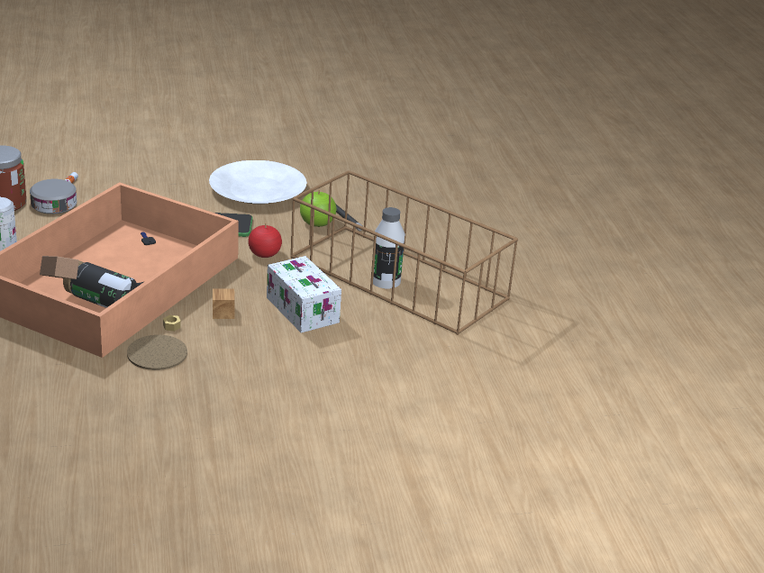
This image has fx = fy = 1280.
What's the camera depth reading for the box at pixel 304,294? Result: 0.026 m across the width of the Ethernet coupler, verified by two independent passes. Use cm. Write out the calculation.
Physical span ≈ 9.6 cm
Edges: (282, 314), (324, 273)
Span in the image = sqrt((324 - 282)^2 + (314 - 273)^2) = 59 px
Depth = focal length * physical span / span in the image = 1280 * 9.6 / 59 = 208.3 cm
